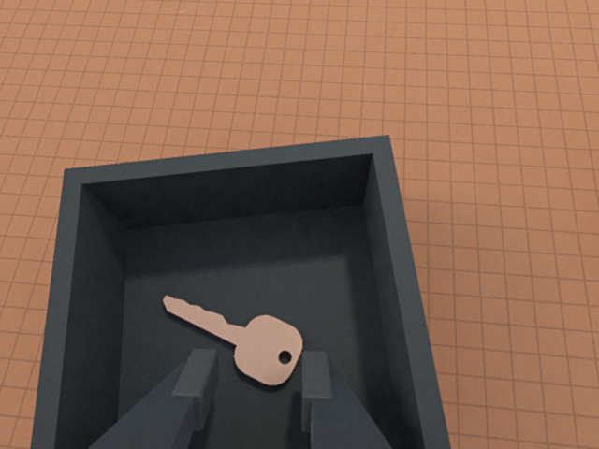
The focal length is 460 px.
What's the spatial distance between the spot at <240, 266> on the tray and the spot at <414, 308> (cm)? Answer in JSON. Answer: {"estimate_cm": 6.3}
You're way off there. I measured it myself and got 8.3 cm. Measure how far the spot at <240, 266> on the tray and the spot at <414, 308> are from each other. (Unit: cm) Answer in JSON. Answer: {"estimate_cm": 8.3}
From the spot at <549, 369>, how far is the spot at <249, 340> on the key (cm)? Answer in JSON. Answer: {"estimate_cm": 11.9}
